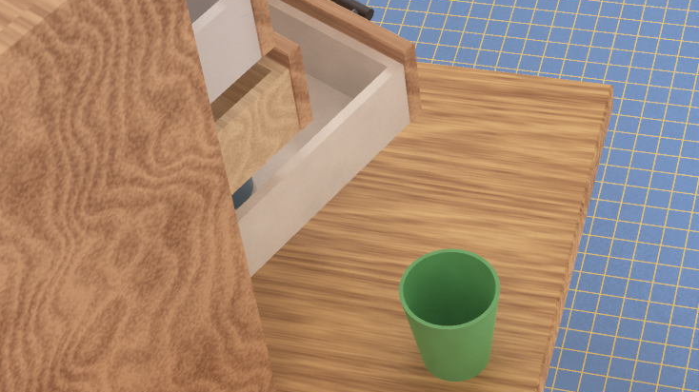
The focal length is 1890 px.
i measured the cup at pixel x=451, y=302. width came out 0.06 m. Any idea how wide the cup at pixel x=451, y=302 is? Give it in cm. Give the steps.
Physical size = 6.0 cm (as stated)
No estimate is needed, so the answer is 6.0 cm.
